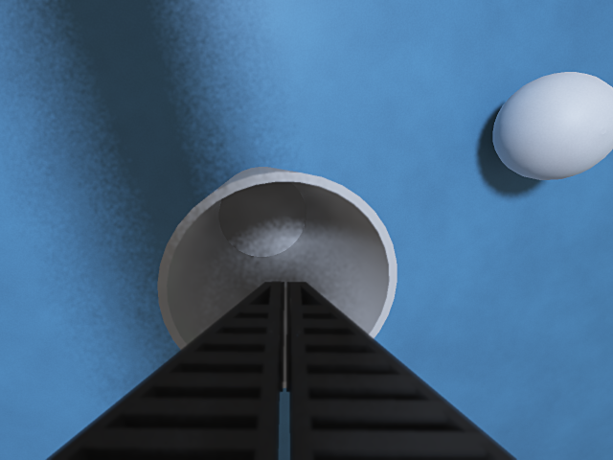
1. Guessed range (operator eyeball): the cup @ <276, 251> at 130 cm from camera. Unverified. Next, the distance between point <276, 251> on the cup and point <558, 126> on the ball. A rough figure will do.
Close to 16 cm.
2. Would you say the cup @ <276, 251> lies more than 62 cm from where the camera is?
No
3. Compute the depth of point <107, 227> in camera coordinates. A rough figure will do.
It's roughly 20 cm from the lens.
